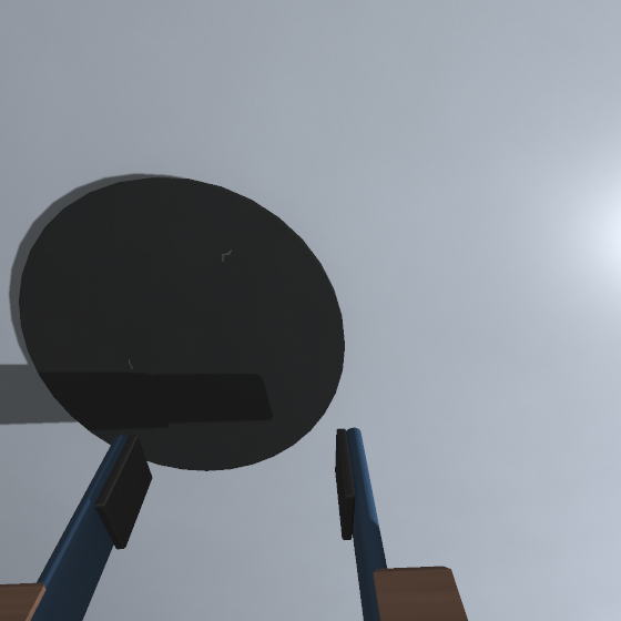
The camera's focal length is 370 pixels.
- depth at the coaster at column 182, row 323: 11.1 centimeters
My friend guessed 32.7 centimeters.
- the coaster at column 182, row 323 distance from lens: 11.1 centimeters
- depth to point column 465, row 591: 16.2 centimeters
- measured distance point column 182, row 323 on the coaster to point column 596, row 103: 12.4 centimeters
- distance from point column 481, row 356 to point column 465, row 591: 11.9 centimeters
